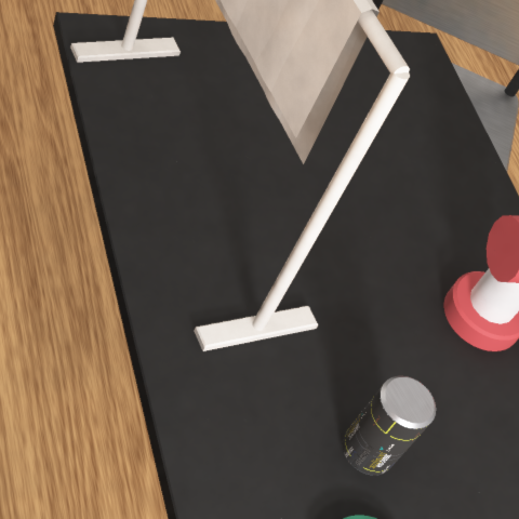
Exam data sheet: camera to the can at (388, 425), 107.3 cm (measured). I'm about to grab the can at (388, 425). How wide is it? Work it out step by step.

Depth ≈ 107.3 cm (as stated)
Edge pixels: (366, 406), (410, 445)
Size in pixels = √((410 − 366)² + (445 − 406)²) = 59 px
Focal length ≈ 1090 px
Physical size = depth × size in pixels / focal length = 107.3 × 59 / 1090 = 5.8 cm
